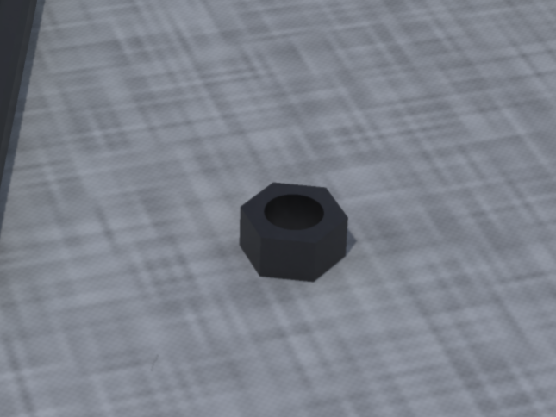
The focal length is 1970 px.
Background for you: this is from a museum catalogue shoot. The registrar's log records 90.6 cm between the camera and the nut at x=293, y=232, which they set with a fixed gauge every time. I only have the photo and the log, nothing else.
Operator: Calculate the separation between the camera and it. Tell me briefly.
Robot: The depth is 90.6 cm.
